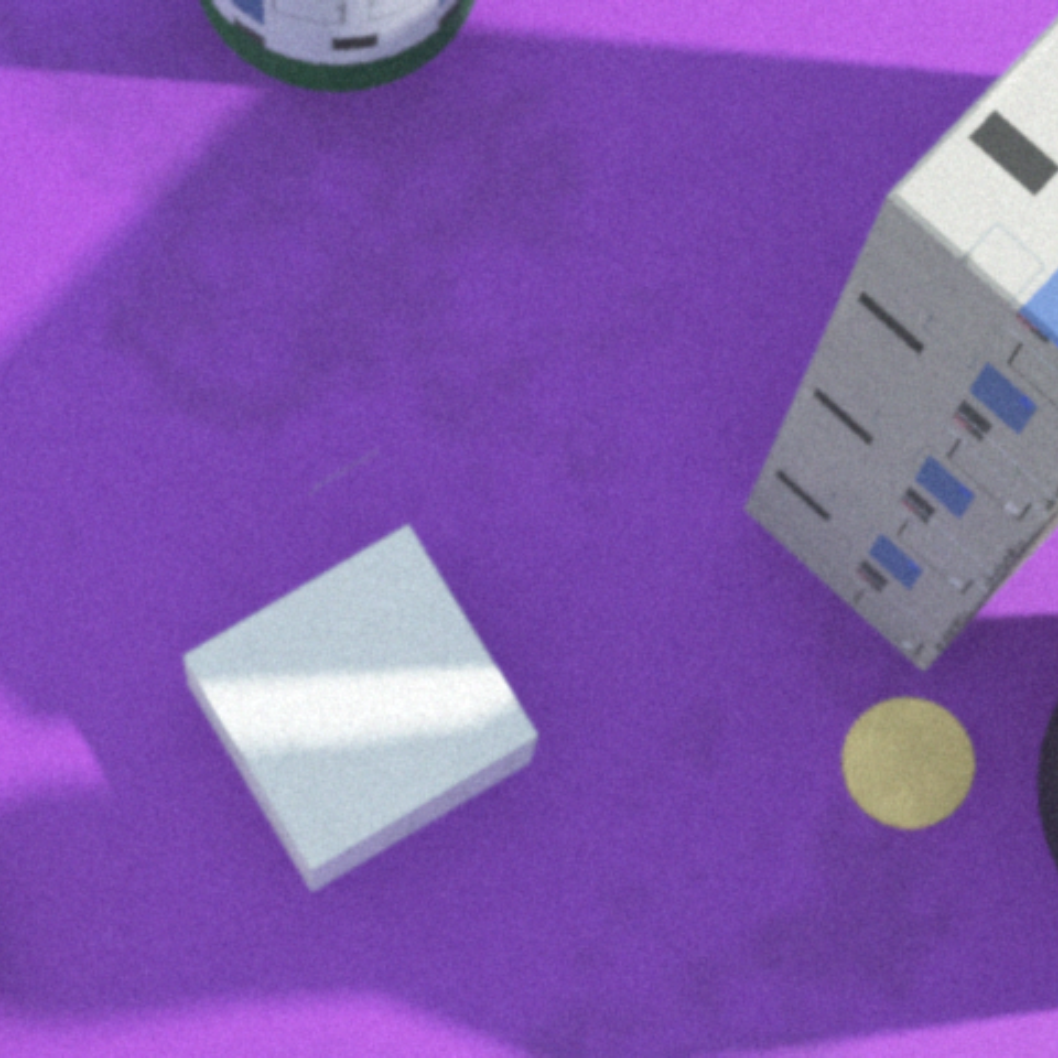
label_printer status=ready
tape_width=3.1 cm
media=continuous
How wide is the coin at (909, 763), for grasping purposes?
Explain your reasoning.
Depth ≈ 65.8 cm
Endpoints: (843, 762), (973, 762)
Size in the image = 973 − 843 = 130 px
Focal length ≈ 4150 px
True size = depth × size in the image / focal length = 65.8 × 130 / 4150 = 2.1 cm
